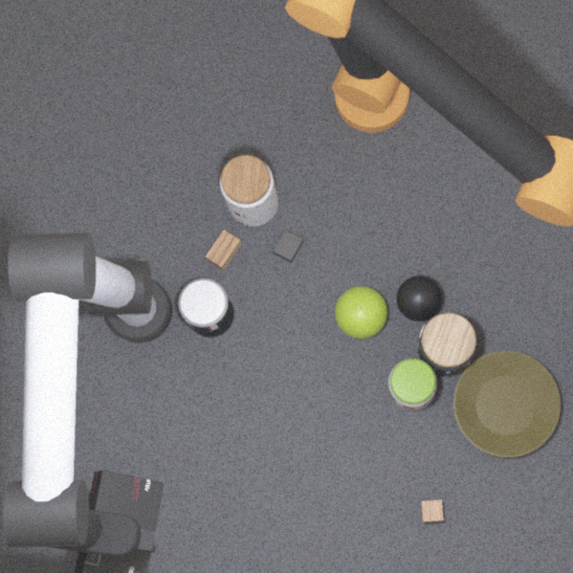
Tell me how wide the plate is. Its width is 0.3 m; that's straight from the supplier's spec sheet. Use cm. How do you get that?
Real span = 30.0 cm (your figure)
There's nothing to calculate: the width is 30.0 cm.
